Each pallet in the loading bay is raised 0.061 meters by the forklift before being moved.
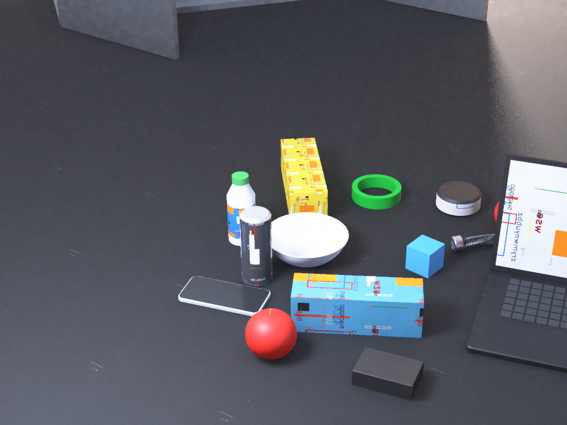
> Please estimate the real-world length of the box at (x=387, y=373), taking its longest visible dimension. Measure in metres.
0.1 meters
